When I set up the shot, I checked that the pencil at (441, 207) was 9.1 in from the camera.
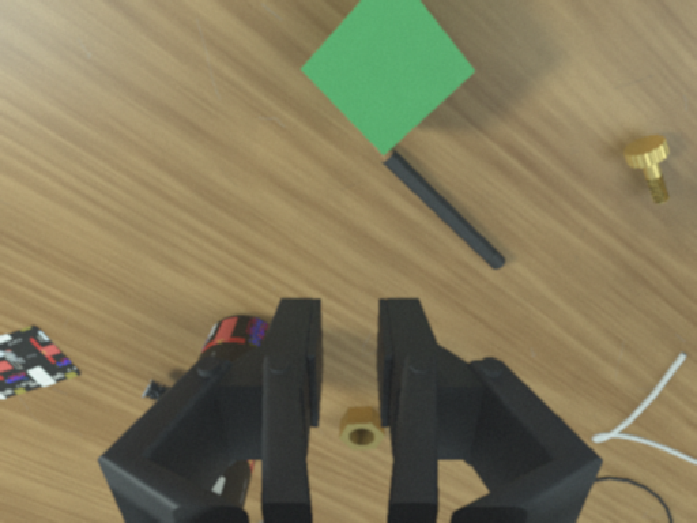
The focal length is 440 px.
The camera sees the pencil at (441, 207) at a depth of 9.1 in.
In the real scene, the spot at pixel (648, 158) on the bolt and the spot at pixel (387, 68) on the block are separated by 5.3 in, point to point.
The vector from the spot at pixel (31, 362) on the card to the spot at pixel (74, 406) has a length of 1.9 in.
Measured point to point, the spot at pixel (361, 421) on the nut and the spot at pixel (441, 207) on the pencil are 6.5 in apart.
